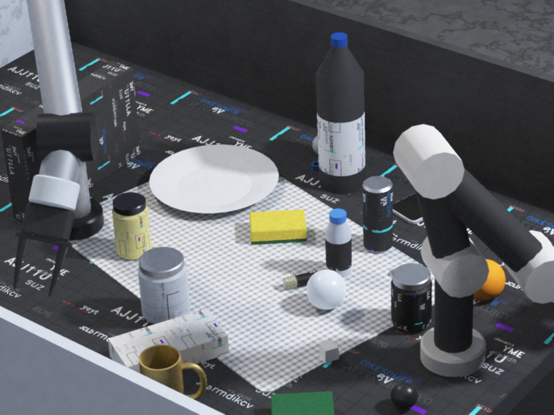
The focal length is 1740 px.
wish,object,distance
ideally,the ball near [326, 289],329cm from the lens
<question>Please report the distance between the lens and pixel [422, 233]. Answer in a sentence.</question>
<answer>That's 315cm.</answer>
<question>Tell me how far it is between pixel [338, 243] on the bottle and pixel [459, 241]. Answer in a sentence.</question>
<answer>My estimate is 36cm.</answer>
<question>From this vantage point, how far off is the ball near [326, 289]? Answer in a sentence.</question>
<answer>The depth is 291cm.</answer>
